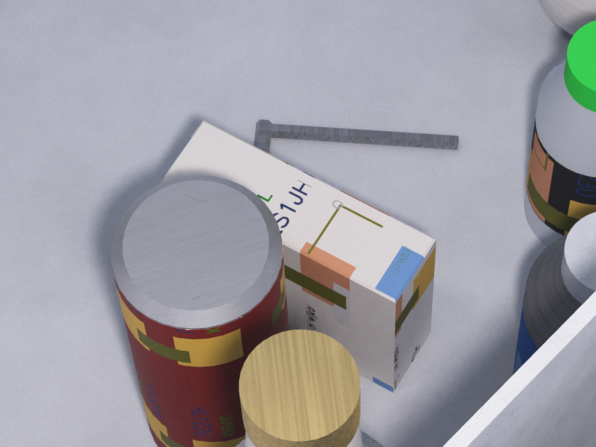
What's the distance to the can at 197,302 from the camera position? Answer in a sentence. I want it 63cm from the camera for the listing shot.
In camera coordinates, the can at 197,302 has a depth of 64.8cm.

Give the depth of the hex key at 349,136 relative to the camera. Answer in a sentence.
The camera sees the hex key at 349,136 at a depth of 82.2cm.

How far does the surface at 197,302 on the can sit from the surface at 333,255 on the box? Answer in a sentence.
The straight-line distance between the surface at 333,255 on the box and the surface at 197,302 on the can is 8.3cm.

